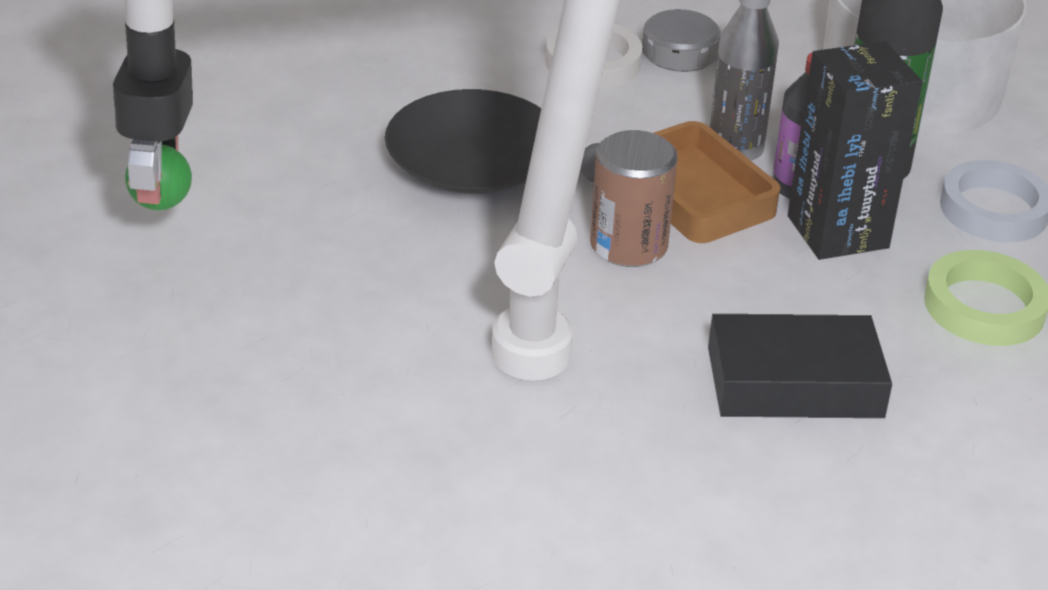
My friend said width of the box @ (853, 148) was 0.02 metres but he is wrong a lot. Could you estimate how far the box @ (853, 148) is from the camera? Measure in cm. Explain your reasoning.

Real span ≈ 10.0 cm
Opposite edges: (798, 142), (907, 158)
Span in the image = √((907 − 798)² + (158 − 142)²) = 110 px
Focal length ≈ 1700 px
Distance = focal length × real span ÷ span in the image = 1700 × 10.0 ÷ 110 = 154.5 cm
